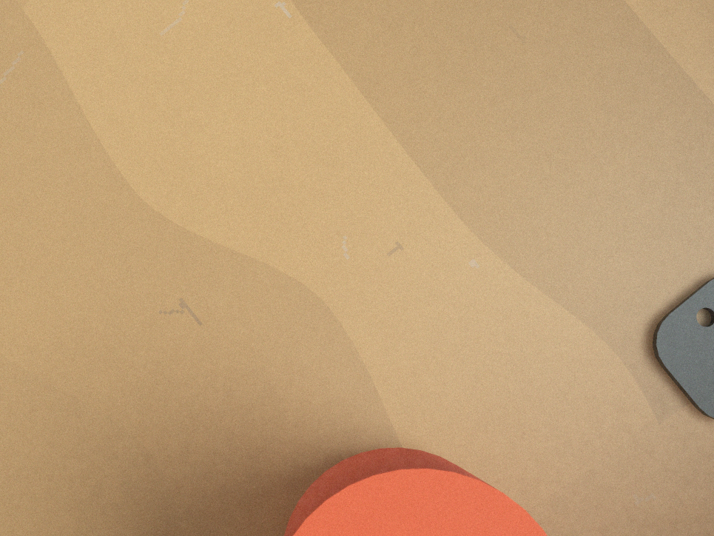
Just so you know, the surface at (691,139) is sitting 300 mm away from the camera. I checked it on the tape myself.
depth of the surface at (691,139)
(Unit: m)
0.3
